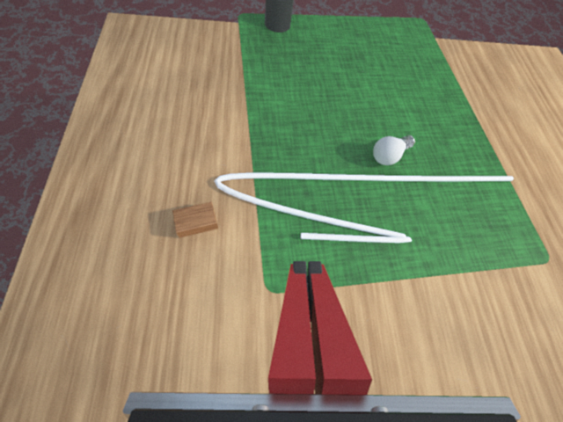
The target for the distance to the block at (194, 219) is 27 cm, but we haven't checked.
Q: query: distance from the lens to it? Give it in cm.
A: 26.1 cm.
